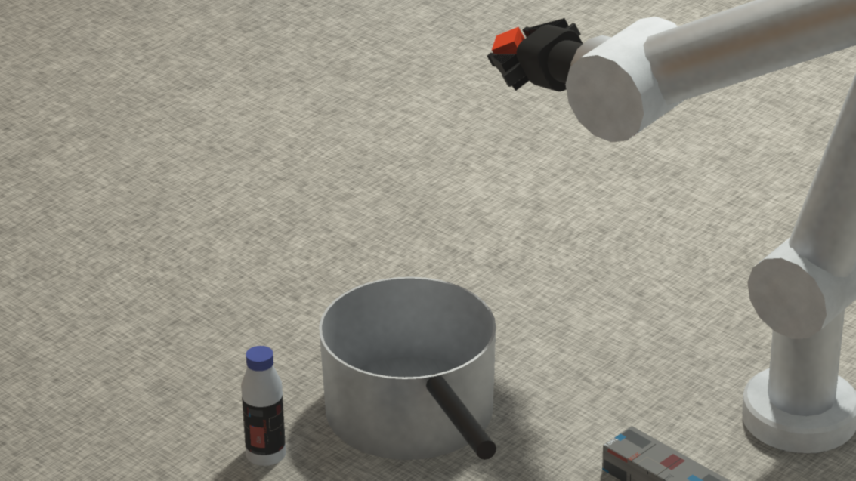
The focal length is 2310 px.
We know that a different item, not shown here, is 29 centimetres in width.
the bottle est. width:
4 centimetres
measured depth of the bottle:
254 centimetres
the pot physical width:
19 centimetres
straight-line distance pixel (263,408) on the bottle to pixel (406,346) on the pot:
26 centimetres
